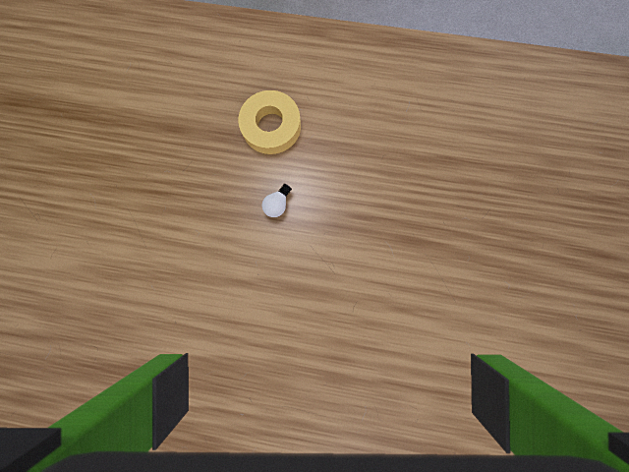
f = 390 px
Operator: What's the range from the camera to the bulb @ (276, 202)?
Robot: about 16.7 in
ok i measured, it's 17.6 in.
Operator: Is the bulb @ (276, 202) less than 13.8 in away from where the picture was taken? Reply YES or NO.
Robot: NO
